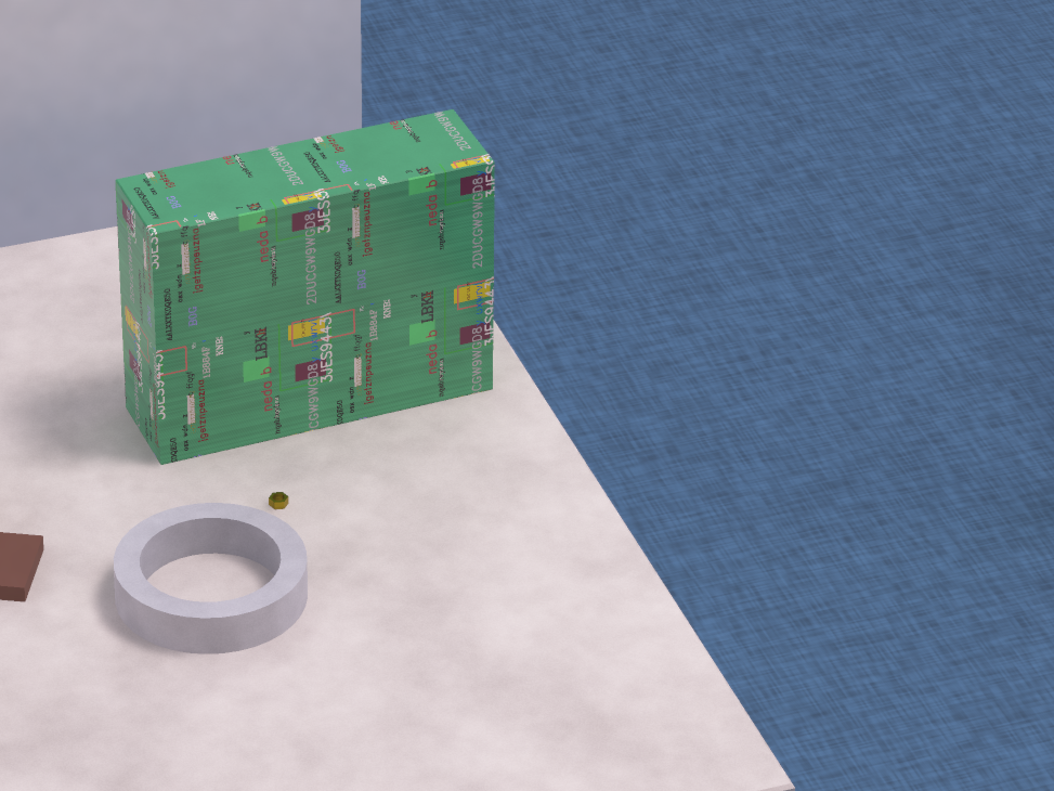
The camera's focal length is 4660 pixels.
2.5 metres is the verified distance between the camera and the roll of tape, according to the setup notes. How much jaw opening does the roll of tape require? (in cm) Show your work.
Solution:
Distance ≈ 250.0 cm (from the question)
Endpoints: (114, 578), (307, 578)
Apparent span = 307 − 114 = 193 px
True span = distance × apparent span / focal length = 250.0 × 193 / 4660 = 10.4 cm
